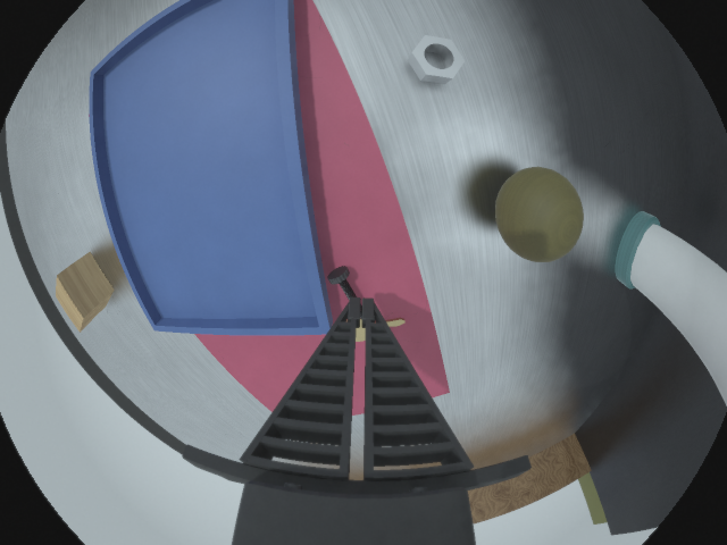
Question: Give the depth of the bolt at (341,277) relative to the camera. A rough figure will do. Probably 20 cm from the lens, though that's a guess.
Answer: roughly 15 cm

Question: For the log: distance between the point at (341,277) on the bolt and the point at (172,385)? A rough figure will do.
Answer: roughly 33 cm

